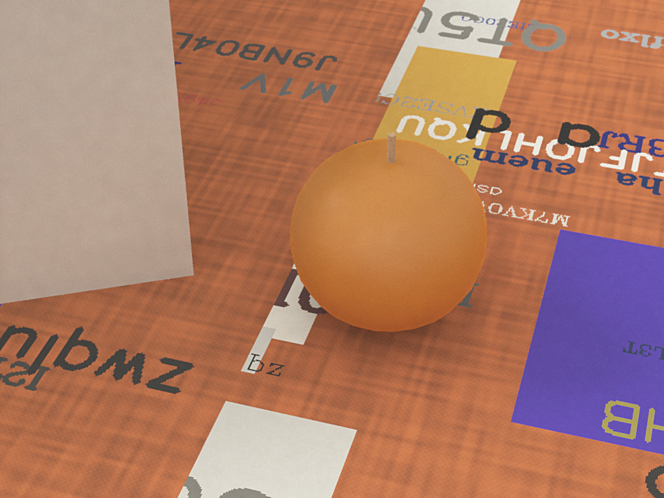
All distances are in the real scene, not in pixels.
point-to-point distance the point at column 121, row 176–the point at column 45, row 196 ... 2.5 cm
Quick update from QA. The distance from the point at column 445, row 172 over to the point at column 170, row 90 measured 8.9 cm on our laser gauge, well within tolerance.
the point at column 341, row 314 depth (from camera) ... 40.2 cm
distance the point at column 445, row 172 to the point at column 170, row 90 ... 8.9 cm
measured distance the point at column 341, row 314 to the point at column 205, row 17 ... 22.9 cm
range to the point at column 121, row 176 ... 41.1 cm
